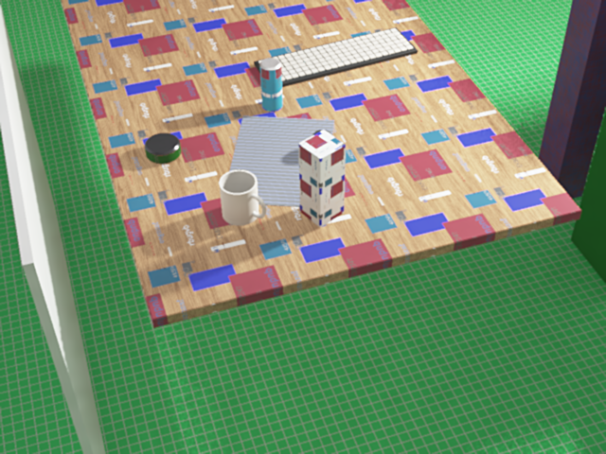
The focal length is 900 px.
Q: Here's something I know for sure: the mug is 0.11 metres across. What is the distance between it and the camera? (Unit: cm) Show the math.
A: True size = 11.0 cm (your figure)
Edges: (221, 200), (257, 195)
Apparent size = √((257 - 221)² + (200 - 195)²) = 36 px
Depth = focal length × true size / apparent size = 900 × 11.0 / 36 = 275.0 cm
